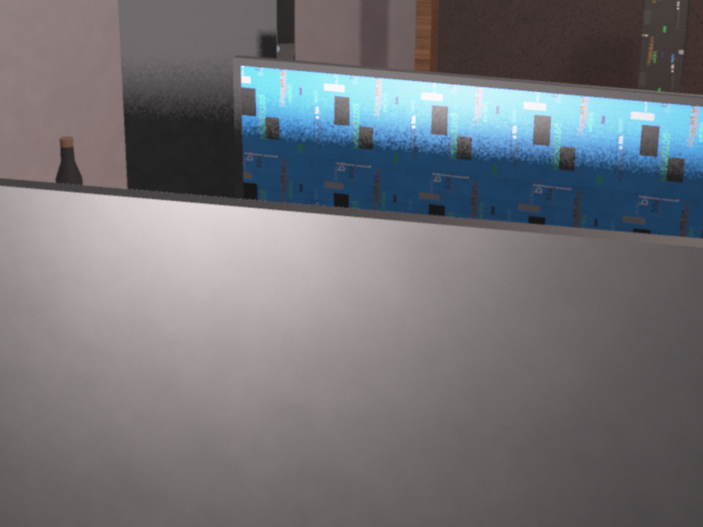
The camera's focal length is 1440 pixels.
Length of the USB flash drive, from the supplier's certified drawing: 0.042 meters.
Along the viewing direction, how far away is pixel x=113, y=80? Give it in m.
4.764
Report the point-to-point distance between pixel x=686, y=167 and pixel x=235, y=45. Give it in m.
0.505
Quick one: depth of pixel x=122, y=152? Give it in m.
4.871
